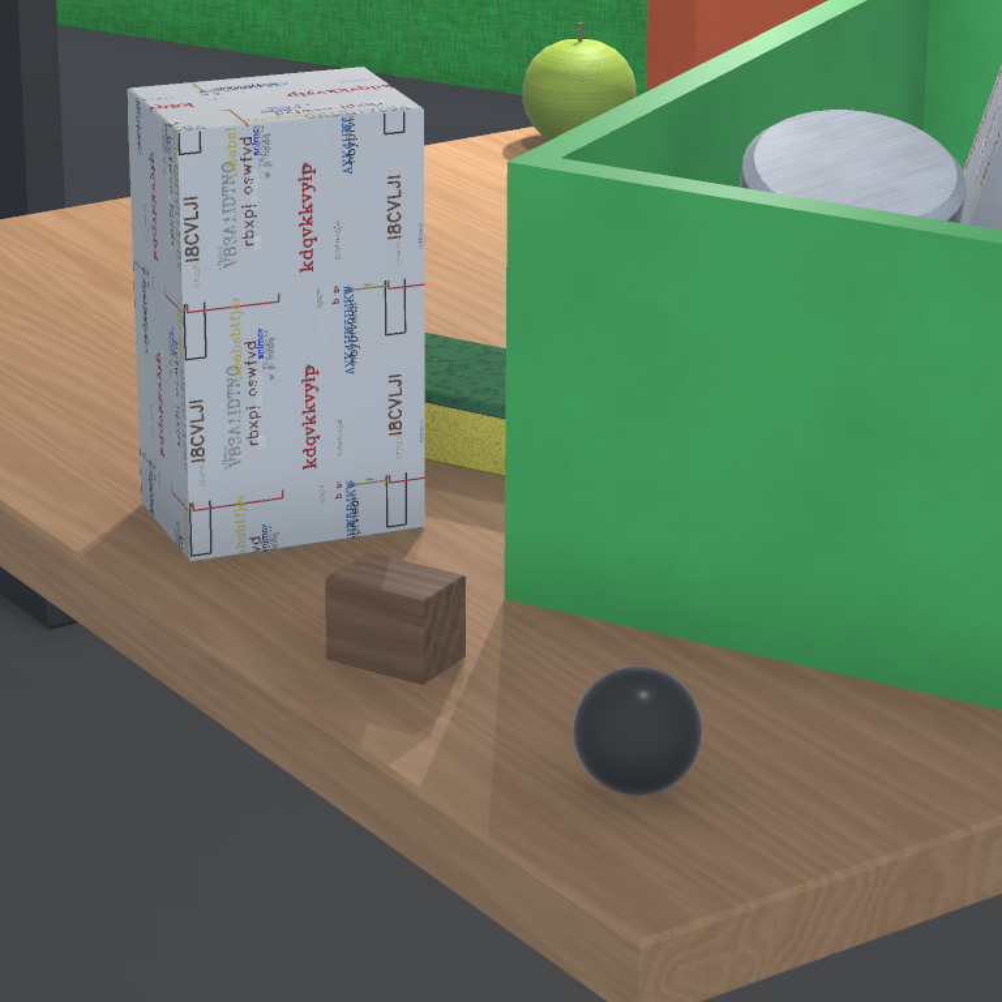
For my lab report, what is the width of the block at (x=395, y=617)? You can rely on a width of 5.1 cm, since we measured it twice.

5.1 cm wide.

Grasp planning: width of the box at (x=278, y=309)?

11.3 cm wide.

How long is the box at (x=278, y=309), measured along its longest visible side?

It's 18.2 cm long.

